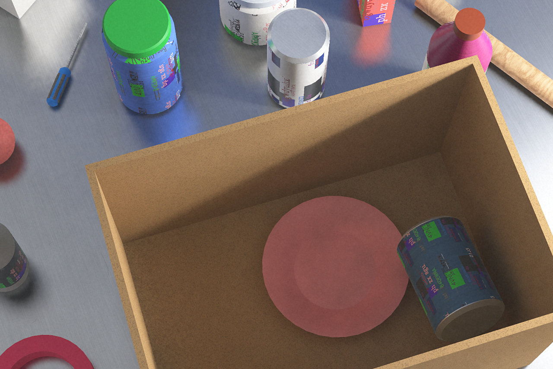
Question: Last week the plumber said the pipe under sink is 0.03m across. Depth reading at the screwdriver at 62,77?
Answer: Looks like 1.284m.

